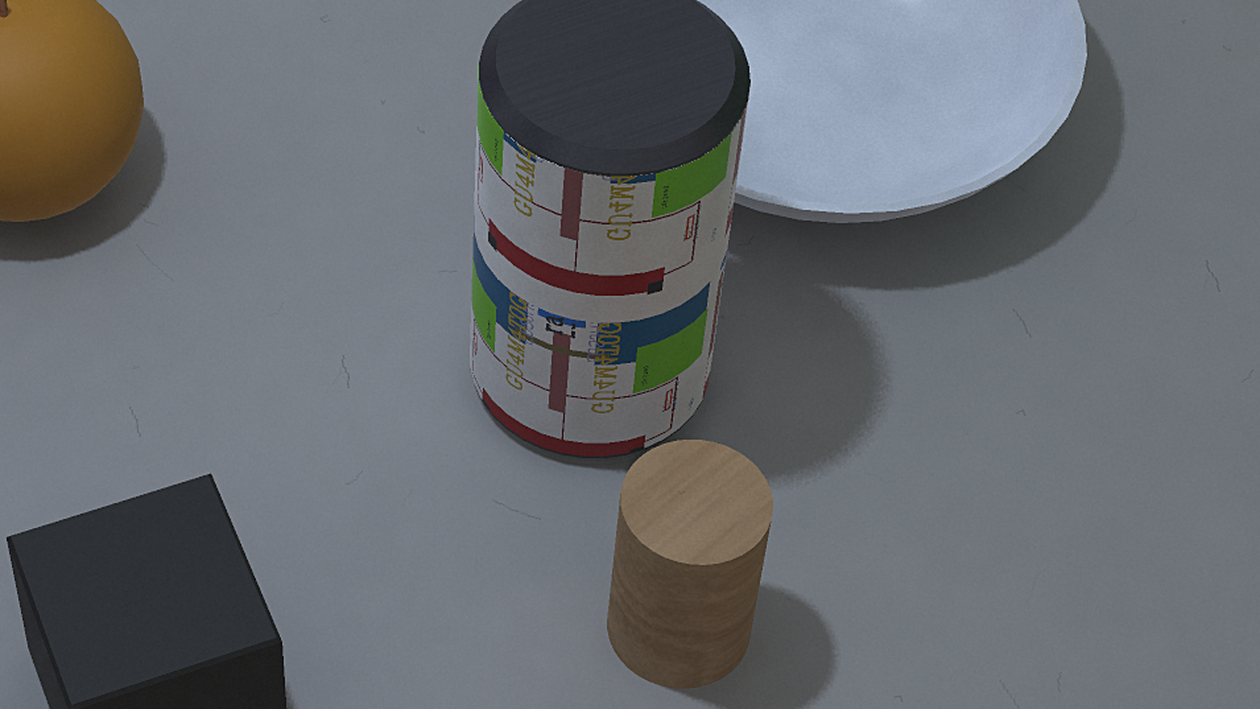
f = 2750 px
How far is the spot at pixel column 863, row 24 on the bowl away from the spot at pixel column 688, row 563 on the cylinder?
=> 248 mm
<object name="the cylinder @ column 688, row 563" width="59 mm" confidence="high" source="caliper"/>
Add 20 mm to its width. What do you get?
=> 79 mm
